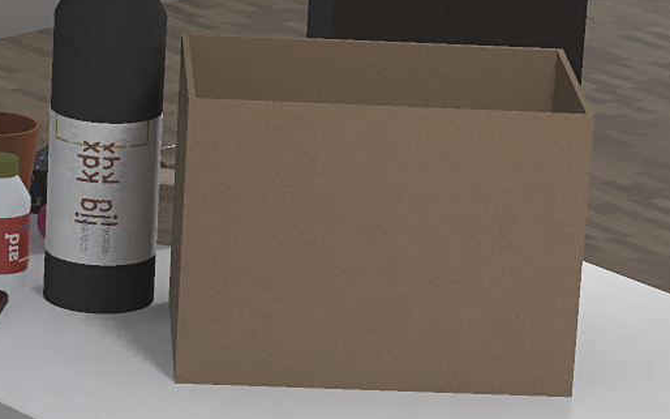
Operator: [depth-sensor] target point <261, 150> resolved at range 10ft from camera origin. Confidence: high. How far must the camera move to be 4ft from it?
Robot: 6ft
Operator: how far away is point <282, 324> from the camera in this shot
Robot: 10ft
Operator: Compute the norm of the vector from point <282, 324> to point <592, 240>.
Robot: 11ft
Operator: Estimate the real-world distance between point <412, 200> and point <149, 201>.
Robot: 1ft
